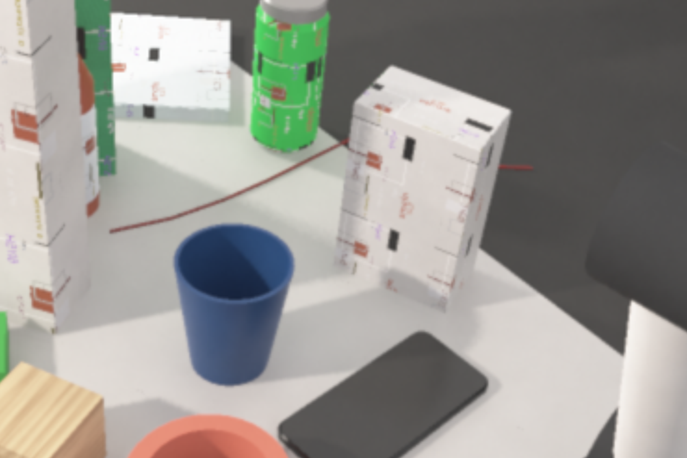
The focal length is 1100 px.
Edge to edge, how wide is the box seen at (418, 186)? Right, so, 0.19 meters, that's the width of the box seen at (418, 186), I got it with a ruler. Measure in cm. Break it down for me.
Physical span ≈ 19.0 cm (your figure)
So the width is 19.0 cm.
